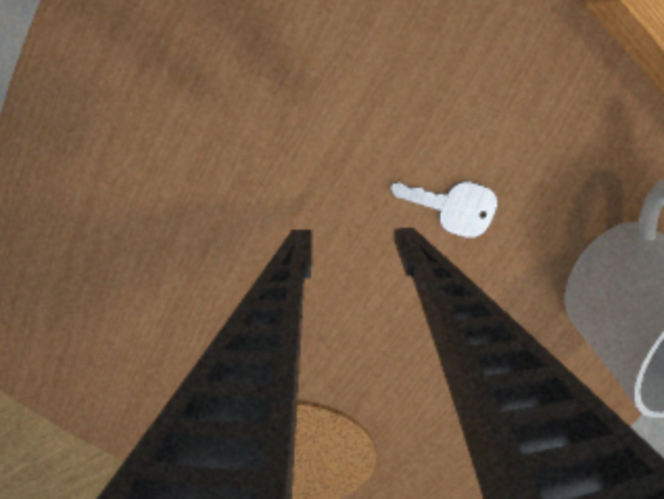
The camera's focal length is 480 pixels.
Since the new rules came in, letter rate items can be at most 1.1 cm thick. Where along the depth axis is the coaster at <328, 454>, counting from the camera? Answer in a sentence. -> Along the camera's viewing axis, the coaster at <328, 454> is 27.9 cm out.
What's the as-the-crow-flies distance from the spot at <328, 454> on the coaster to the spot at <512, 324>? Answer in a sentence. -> The Euclidean distance from the spot at <328, 454> on the coaster to the spot at <512, 324> measures 21.7 cm.
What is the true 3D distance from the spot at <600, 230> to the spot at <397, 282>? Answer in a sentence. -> Between the spot at <600, 230> and the spot at <397, 282>, the distance is 11 cm.
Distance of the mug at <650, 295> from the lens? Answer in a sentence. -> In camera coordinates, the mug at <650, 295> has a depth of 17.5 cm.
